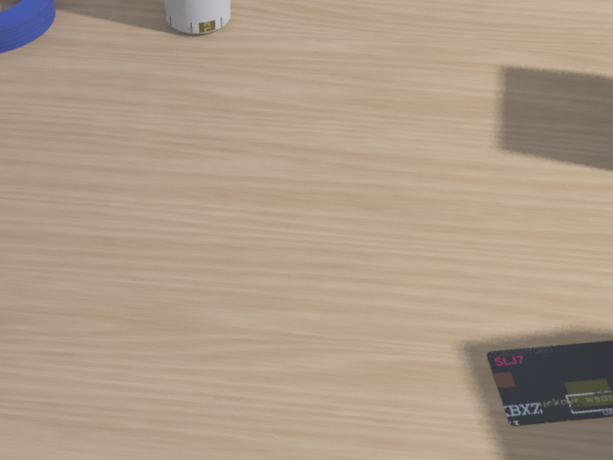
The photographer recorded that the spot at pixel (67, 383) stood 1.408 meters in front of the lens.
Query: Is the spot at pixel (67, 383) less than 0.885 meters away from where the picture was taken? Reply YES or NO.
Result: NO.
